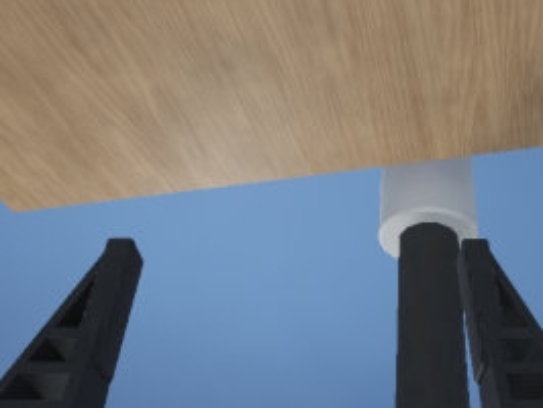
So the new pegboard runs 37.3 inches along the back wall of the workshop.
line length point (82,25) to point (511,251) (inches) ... 58.6
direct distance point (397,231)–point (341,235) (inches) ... 46.4
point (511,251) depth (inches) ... 63.7
